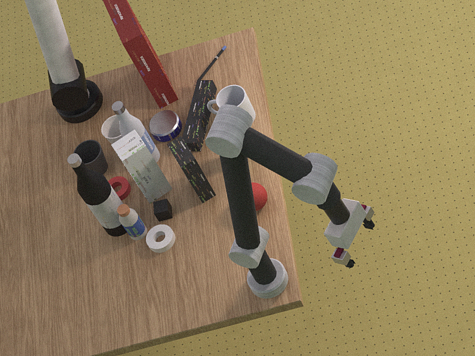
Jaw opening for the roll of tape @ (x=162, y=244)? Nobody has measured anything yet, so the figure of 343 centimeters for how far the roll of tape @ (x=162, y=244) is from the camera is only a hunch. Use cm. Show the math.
Depth ≈ 331.9 cm
Endpoints: (148, 246), (172, 230)
Size in the image = √((172 − 148)² + (246 − 230)²) = 29 px
Focal length ≈ 1330 px
Real size = depth × size in the image ÷ focal length = 331.9 × 29 ÷ 1330 = 7.2 cm
